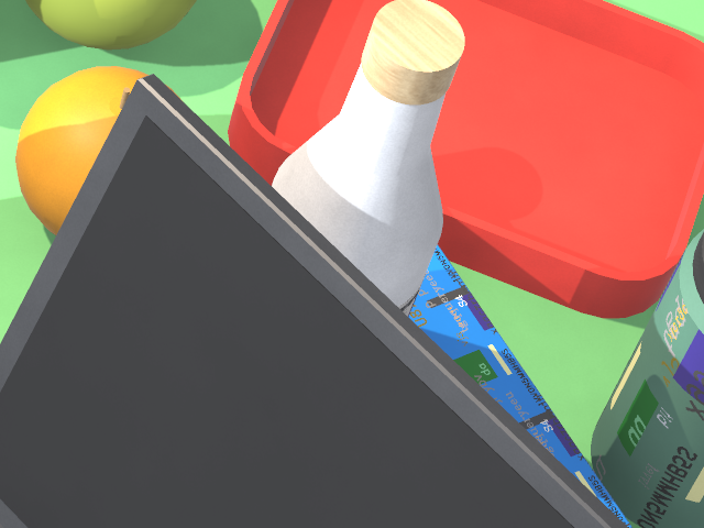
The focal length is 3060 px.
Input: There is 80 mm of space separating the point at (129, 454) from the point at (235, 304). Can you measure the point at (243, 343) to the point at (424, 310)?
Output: About 162 mm.
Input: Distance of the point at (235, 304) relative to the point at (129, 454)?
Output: 80 mm.
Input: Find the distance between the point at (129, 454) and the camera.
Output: About 1033 mm.
